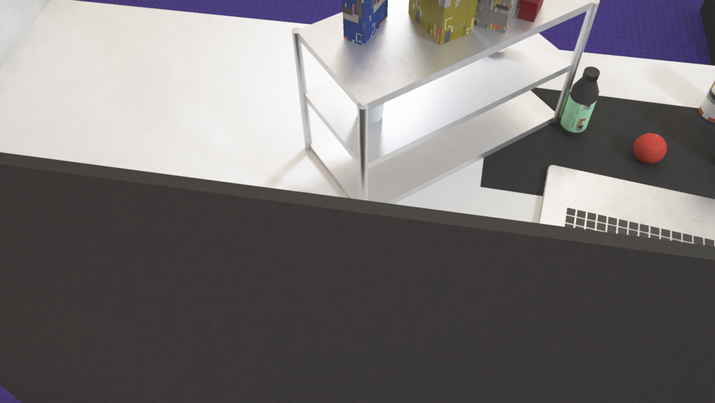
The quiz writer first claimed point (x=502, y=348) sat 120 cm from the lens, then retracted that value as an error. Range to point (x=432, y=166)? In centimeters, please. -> 131.3 cm.
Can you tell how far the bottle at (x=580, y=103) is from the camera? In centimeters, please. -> 130.2 cm.
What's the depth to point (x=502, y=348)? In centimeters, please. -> 106.1 cm.
